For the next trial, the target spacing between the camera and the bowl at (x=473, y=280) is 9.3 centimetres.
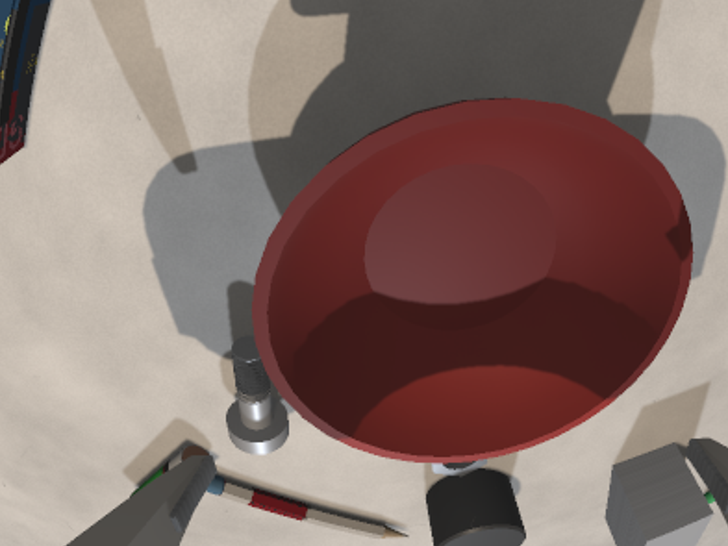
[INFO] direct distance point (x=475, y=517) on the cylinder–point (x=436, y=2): 16.3 centimetres
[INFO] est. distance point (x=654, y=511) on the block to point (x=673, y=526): 1.1 centimetres
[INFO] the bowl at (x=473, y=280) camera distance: 12.6 centimetres
